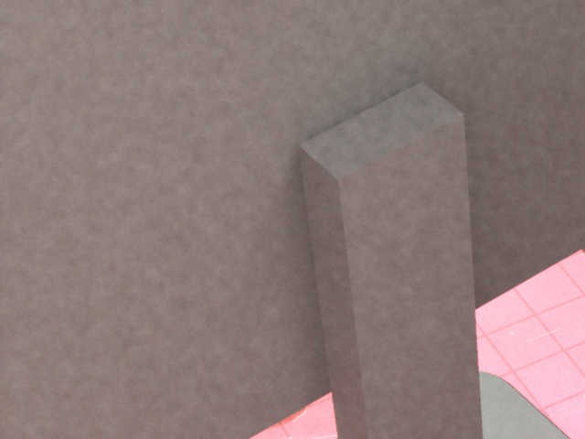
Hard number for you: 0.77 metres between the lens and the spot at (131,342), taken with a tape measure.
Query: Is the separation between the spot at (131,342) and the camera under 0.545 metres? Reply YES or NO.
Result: NO.
